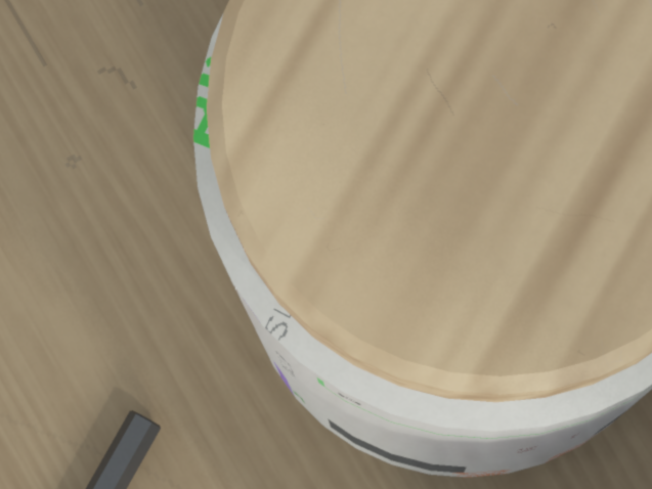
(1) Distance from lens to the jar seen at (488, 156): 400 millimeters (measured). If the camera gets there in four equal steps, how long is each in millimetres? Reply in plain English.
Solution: Going by the figure you gave, it's 100 millimeters.
